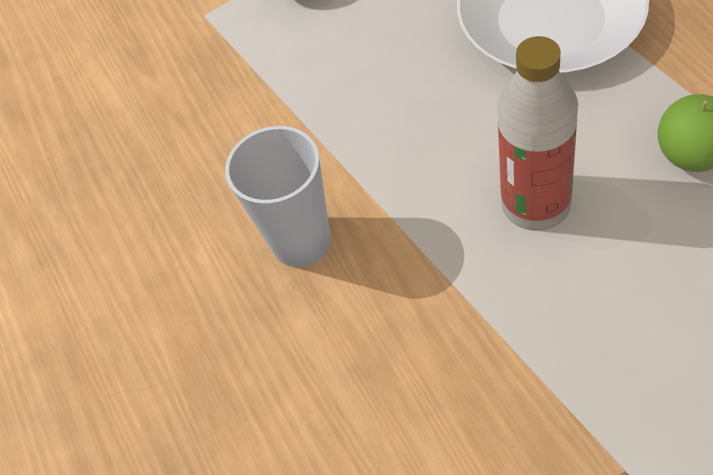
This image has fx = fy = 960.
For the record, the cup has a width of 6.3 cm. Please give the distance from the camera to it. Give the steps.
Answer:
True size = 6.3 cm, as given
Edge pixels: (240, 203), (323, 191)
Size in pixels = sqrt((323 - 240)^2 + (203 - 191)^2) = 84 px
Distance = focal length * true size / size in pixels = 960 * 6.3 / 84 = 72.0 cm
